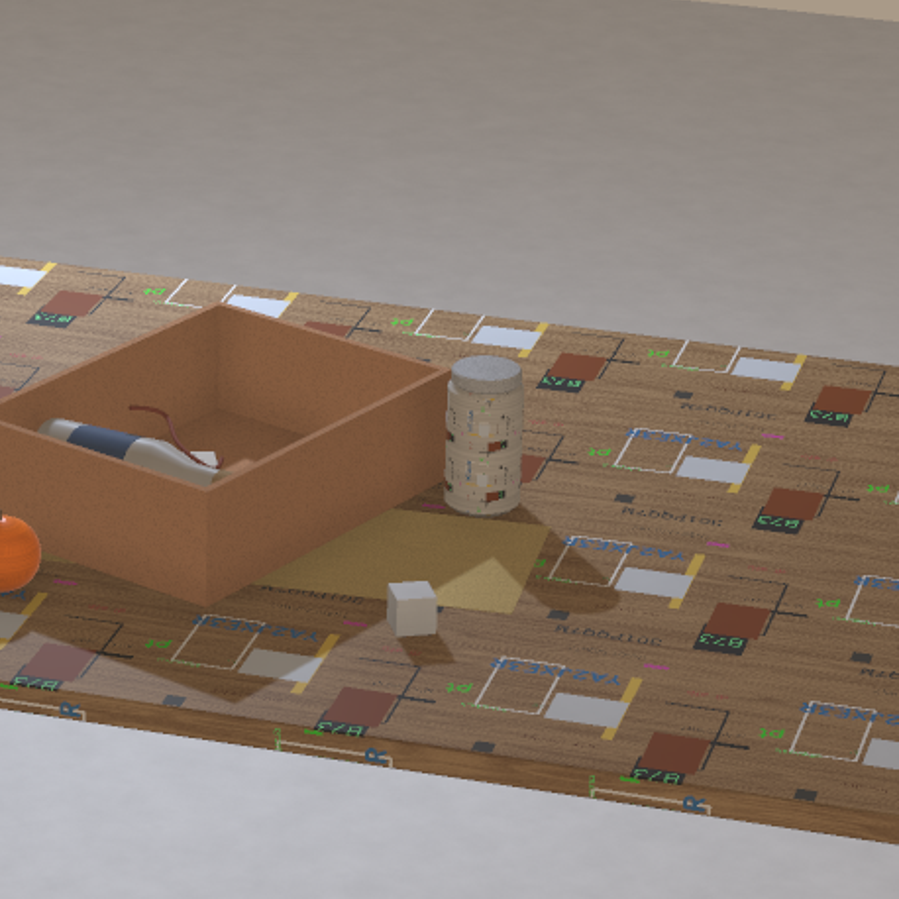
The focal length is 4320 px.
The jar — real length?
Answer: 16 centimetres
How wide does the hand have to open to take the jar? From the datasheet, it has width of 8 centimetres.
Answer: 8 centimetres
